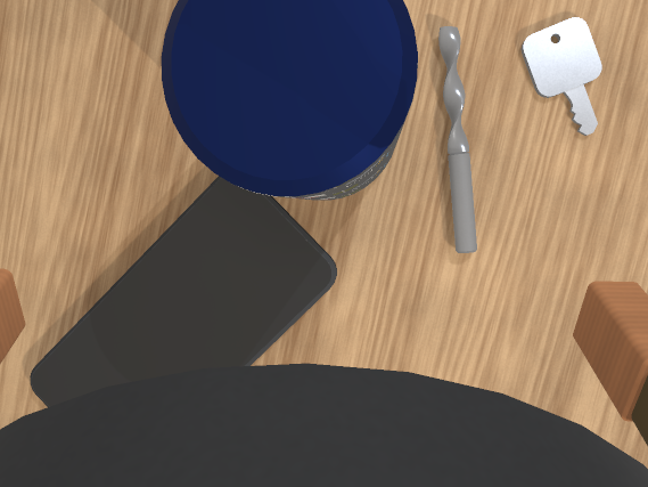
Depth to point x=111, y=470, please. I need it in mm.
33 millimeters

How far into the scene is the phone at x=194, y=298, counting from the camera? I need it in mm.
273 millimeters

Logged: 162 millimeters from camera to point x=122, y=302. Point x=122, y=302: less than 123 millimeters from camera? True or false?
false

